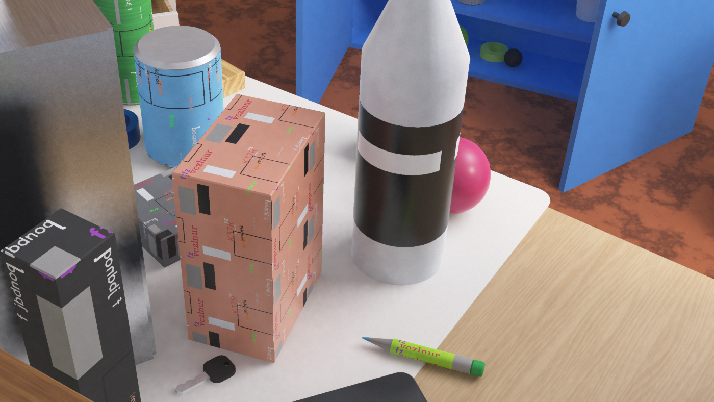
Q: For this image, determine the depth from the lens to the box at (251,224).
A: 59cm.
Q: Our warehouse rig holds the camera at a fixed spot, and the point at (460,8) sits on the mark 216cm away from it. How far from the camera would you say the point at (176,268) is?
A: 74cm.
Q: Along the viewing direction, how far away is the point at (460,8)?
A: 216cm.
